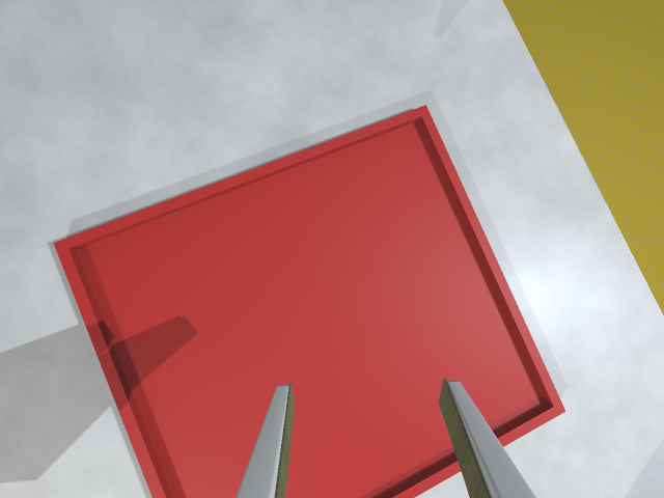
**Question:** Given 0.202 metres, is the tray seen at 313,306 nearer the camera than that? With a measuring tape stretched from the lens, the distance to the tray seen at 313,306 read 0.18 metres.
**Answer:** Yep

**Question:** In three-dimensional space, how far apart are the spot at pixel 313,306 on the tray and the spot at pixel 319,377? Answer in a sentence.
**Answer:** A string stretched from the spot at pixel 313,306 on the tray to the spot at pixel 319,377 would measure 0.04 metres.

